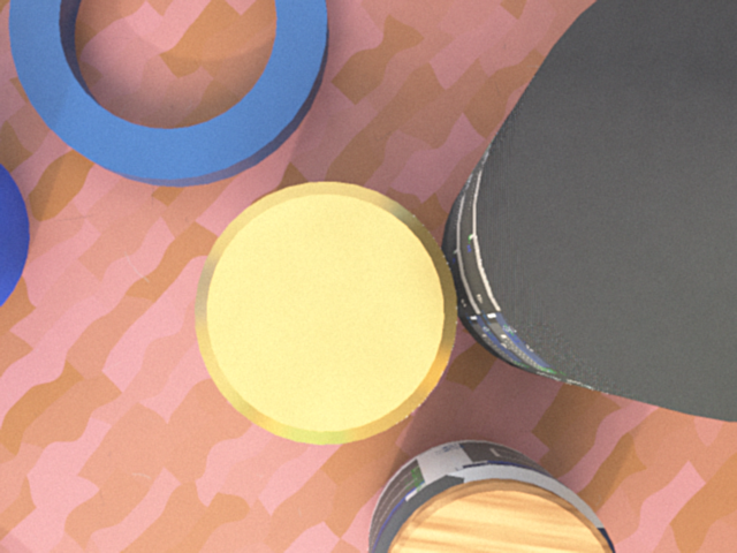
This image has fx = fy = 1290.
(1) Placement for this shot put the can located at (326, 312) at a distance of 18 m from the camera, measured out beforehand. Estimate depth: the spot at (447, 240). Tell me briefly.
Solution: 0.43 m from the camera.
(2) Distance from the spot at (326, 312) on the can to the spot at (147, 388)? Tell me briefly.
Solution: My estimate is 0.13 m.
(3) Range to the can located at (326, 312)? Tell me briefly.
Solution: 18 m can't be right. It looks like about 0.36 m.
